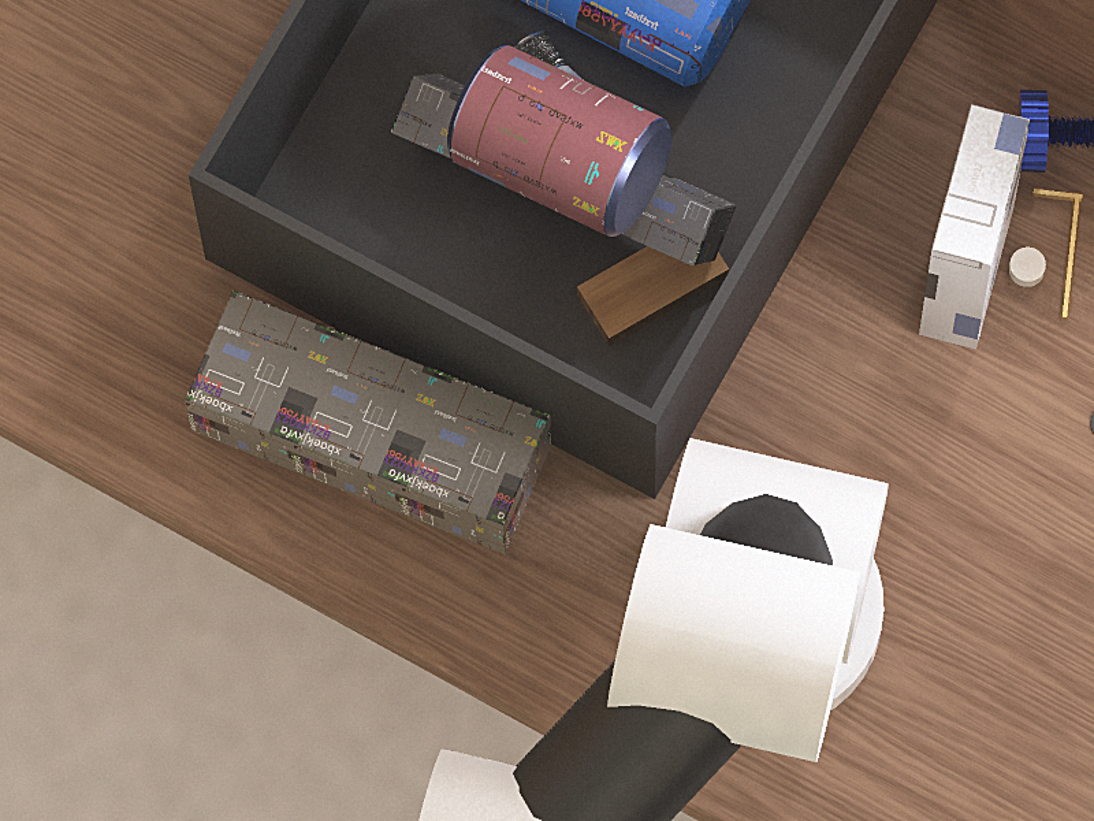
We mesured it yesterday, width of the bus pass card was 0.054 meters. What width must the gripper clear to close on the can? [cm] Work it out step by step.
Distance from the camera ≈ 403.5 cm
Endpoints: (530, 199), (586, 83)
Size in the image = √((586 - 530)² + (199 - 83)²) = 129 px
Focal length ≈ 7110 px
True size = distance from the camera · size in the image / focal length = 403.5 · 129 / 7110 = 7.3 cm
